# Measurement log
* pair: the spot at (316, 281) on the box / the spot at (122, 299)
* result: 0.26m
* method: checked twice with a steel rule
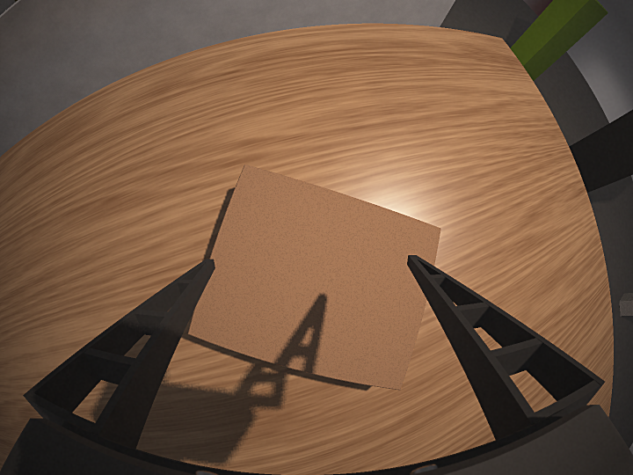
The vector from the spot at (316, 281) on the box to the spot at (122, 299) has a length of 0.26m.
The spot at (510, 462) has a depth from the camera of 0.031m.
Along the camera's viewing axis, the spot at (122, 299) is 0.293m out.
